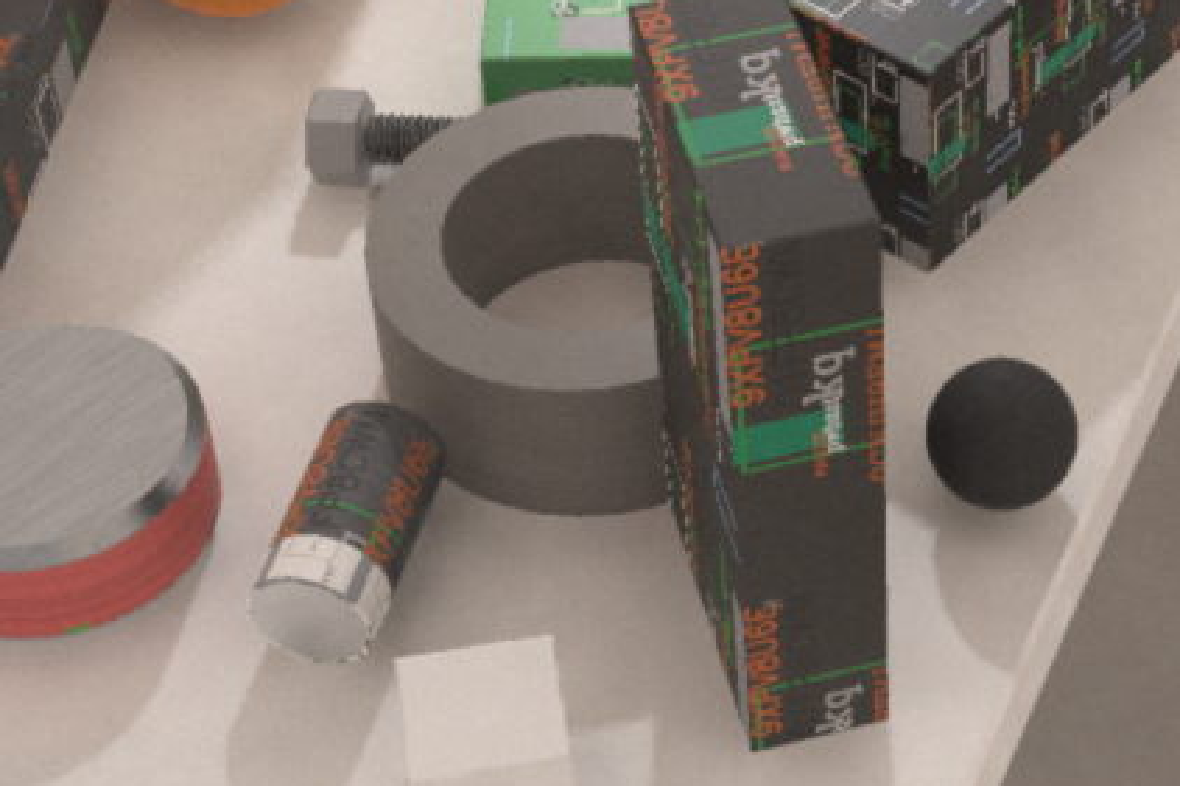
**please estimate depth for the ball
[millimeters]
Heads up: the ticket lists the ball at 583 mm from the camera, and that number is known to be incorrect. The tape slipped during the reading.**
827 mm or so.

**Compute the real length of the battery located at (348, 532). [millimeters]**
Maybe 68 mm.

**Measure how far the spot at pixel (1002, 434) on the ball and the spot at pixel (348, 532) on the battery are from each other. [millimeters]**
Just about 165 mm.

